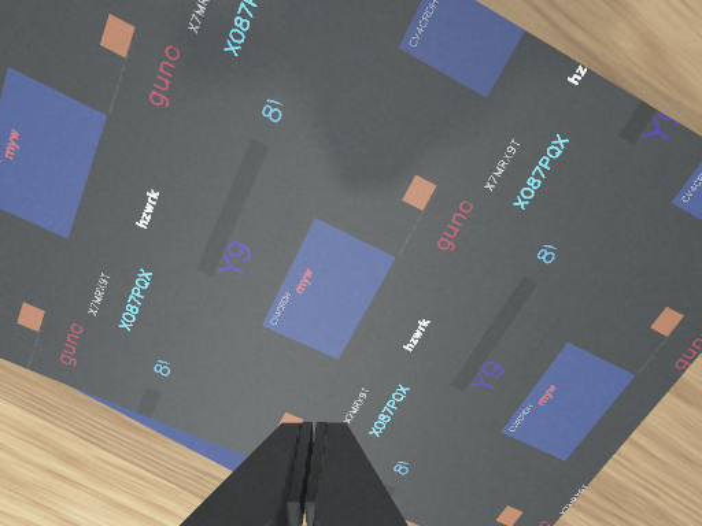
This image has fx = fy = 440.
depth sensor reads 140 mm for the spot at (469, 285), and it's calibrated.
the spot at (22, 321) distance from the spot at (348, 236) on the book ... 110 mm
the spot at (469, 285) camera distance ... 140 mm
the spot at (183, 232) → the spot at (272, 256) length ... 28 mm
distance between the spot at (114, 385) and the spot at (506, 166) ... 146 mm
